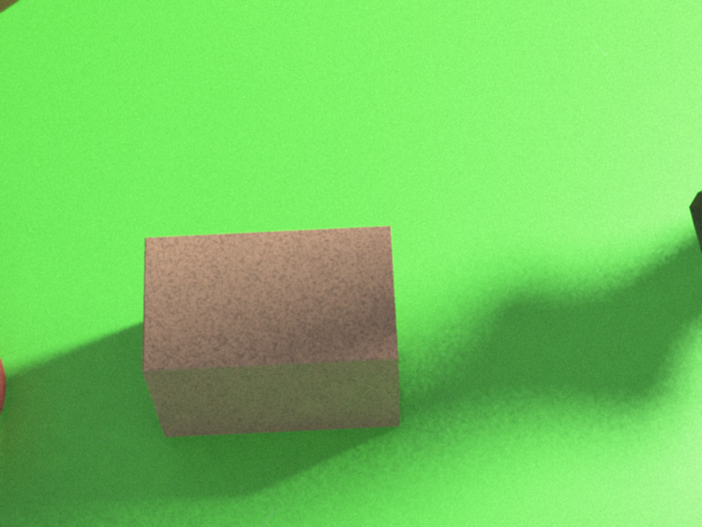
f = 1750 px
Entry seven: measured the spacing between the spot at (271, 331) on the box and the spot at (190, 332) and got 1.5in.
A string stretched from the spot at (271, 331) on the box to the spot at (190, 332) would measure 1.5in.
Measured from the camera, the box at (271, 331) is 32.3in away.
